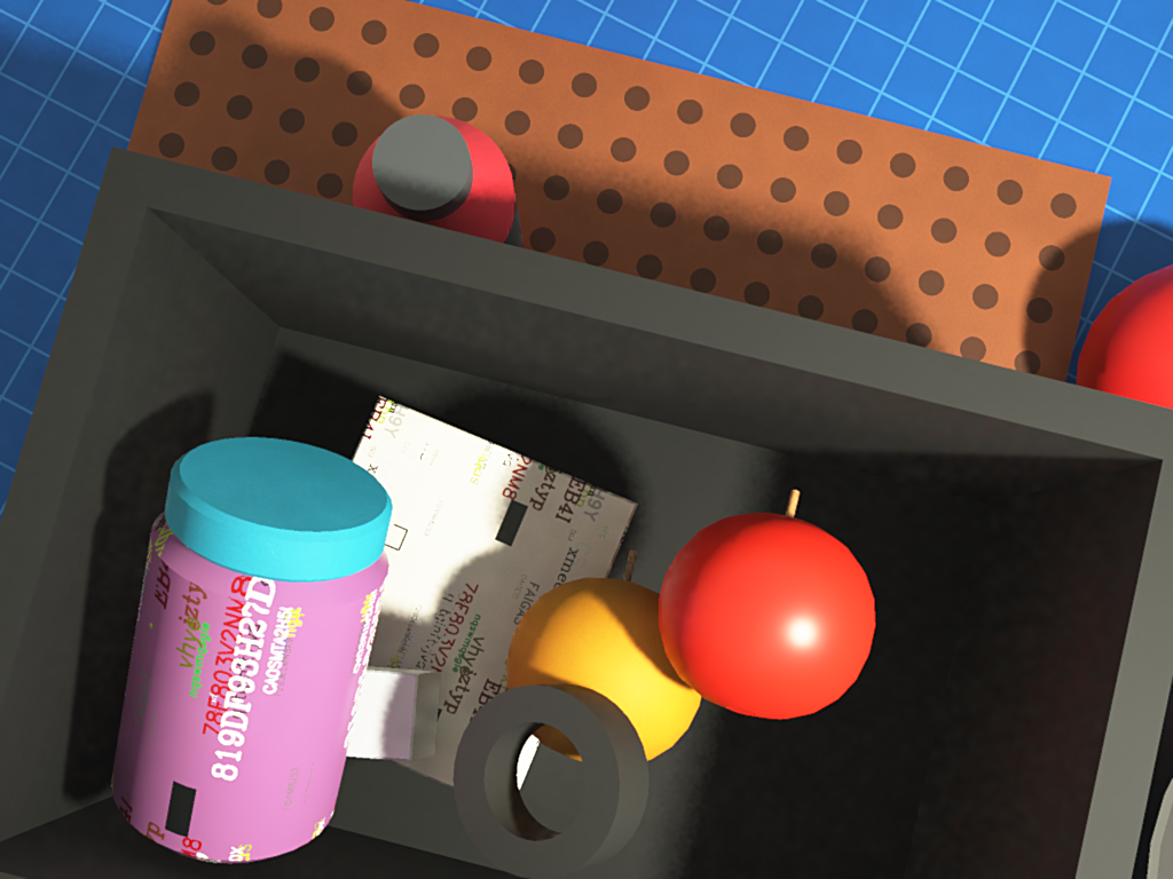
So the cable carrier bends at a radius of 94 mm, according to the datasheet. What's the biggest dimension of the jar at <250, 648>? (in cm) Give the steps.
Depth ≈ 40.8 cm
Edges: (220, 862), (287, 440)
Apparent size = sqrt((287 - 220)^2 + (862 - 440)^2) = 427 px
Focal length ≈ 1460 px
Physical size = depth * apparent size / focal length = 40.8 * 427 / 1460 = 11.9 cm
